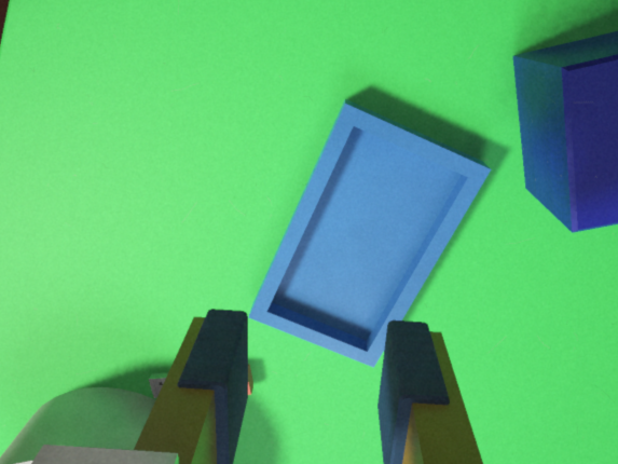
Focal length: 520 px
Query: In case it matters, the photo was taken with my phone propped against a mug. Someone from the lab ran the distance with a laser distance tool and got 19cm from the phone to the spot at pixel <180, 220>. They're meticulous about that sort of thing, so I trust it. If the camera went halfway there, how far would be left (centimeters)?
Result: 9.5cm
